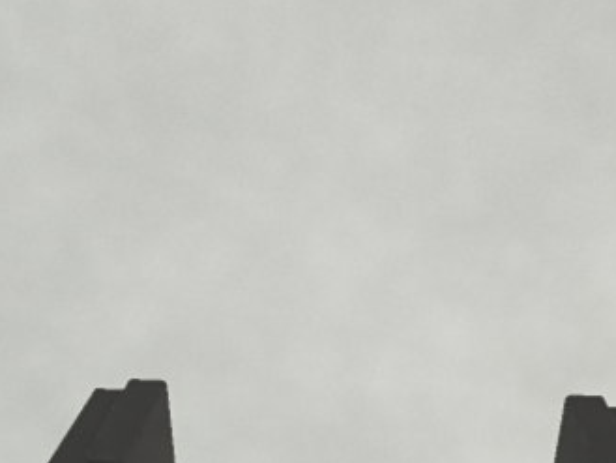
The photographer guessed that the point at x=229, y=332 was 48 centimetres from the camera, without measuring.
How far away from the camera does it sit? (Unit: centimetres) 19
